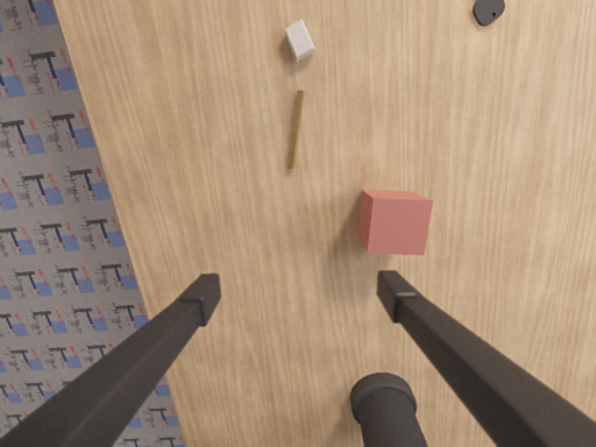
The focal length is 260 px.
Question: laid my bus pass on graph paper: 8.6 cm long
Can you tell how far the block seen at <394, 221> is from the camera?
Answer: It's 24.8 cm away.

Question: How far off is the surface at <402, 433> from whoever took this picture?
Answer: About 29.1 cm.

